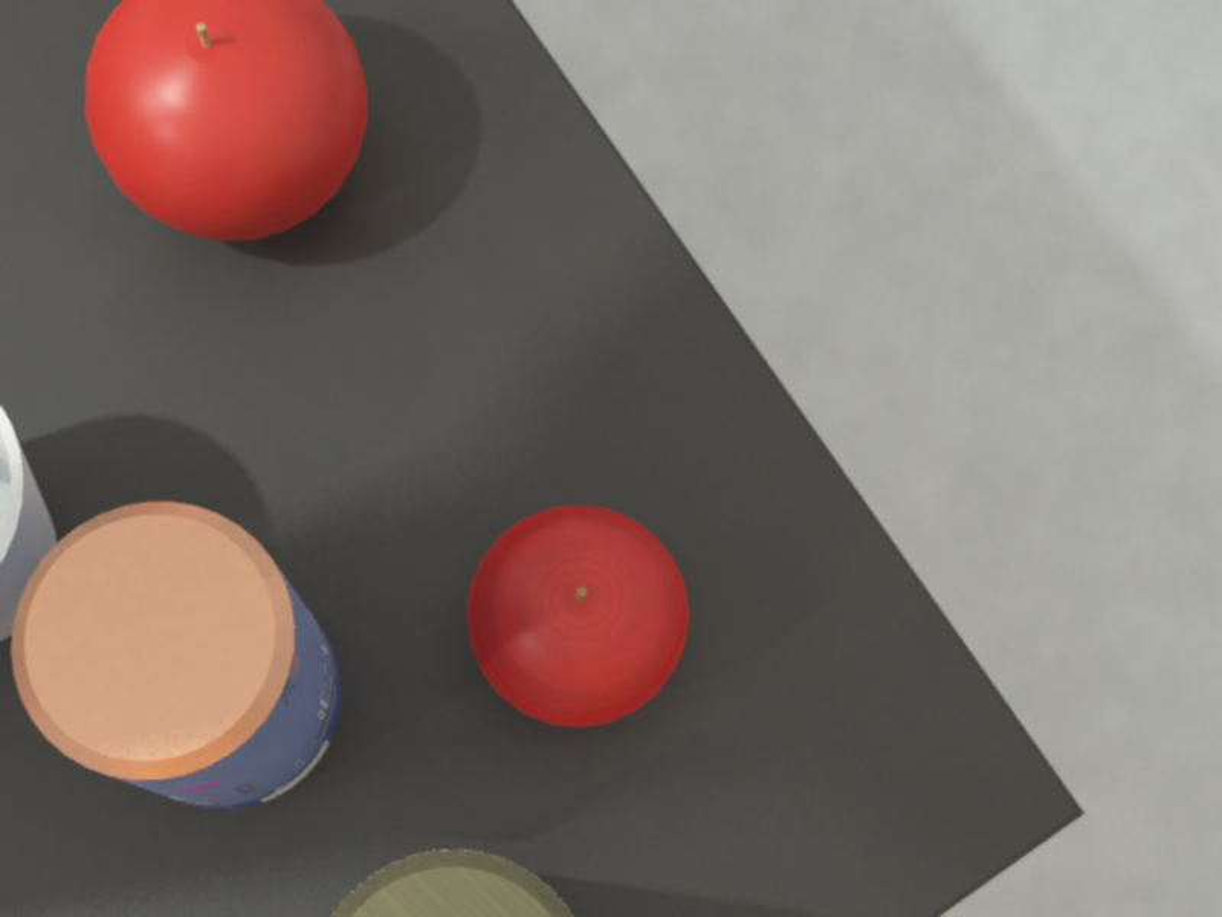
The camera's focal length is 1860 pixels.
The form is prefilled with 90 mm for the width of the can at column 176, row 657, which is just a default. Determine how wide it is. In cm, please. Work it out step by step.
Depth: about 43.6 cm
Opposite edges: (135, 785), (228, 519)
Span in the image = sqrt((228 - 135)^2 + (785 - 519)^2) = 282 px
Real span = depth * span in the image / focal length = 43.6 * 282 / 1860 = 6.6 cm
